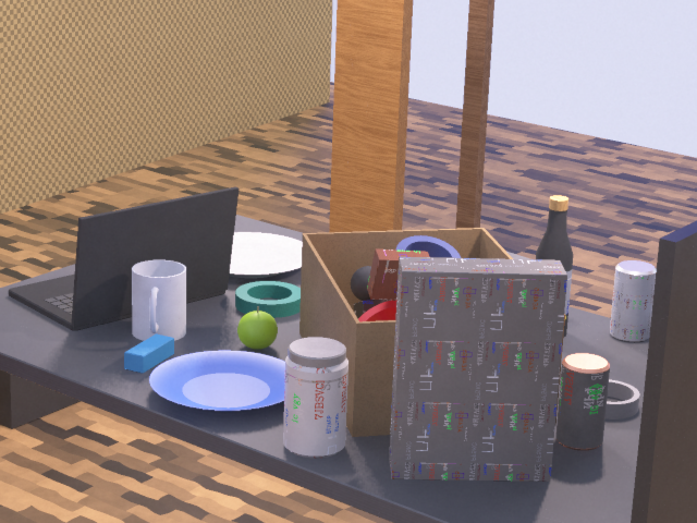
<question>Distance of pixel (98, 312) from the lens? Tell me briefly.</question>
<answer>Approximately 8.8 ft.</answer>
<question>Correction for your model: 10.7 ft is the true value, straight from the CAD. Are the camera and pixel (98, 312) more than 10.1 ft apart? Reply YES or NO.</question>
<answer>YES</answer>
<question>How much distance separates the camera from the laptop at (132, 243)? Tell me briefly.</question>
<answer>10.7 ft.</answer>
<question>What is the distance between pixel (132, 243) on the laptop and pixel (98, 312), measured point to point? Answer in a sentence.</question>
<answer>It comes to 0.5 ft.</answer>
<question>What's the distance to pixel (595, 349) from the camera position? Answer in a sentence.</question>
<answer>The depth is 10.7 ft.</answer>
